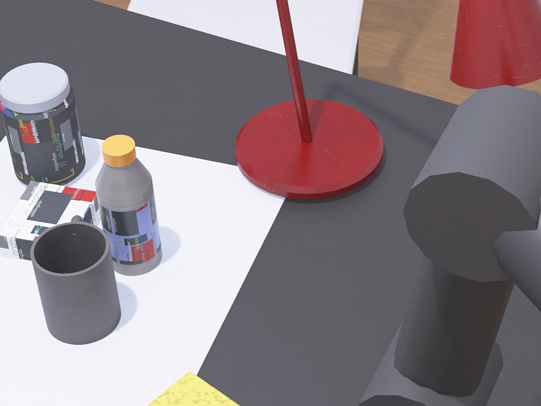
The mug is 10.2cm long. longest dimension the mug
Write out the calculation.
Actual size ≈ 10.2 cm (given)
There's nothing to calculate: the length is 10.2 cm.
